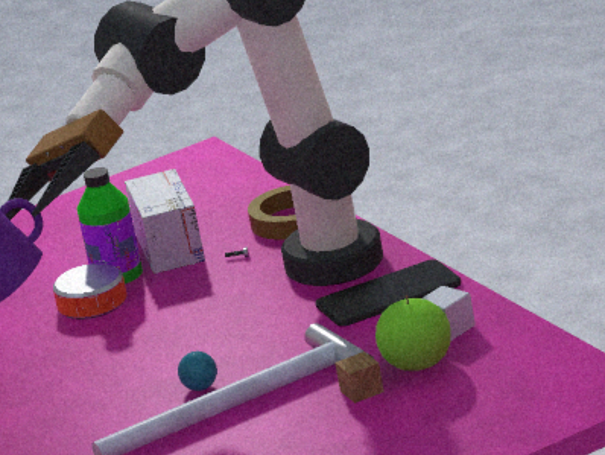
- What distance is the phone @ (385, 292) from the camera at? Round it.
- I'd estimate 12ft.
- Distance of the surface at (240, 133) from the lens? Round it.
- I'd say 20ft.
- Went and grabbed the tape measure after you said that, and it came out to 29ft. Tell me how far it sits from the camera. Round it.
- 29ft, as you mentioned.
